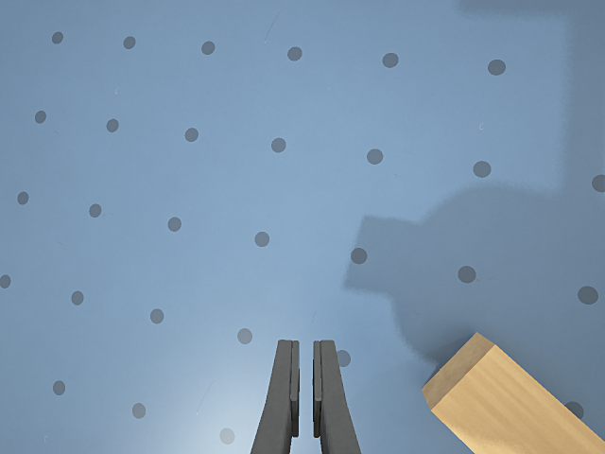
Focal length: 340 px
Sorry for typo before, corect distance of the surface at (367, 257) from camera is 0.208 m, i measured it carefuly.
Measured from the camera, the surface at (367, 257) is 0.208 m away.
